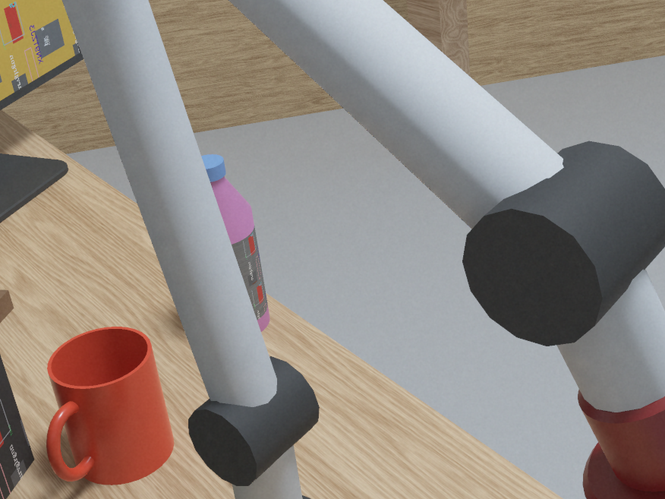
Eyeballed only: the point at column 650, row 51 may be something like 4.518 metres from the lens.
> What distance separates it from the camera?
3.691 metres
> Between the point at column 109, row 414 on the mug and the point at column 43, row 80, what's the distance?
0.74 metres
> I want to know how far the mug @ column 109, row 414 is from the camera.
0.815 metres
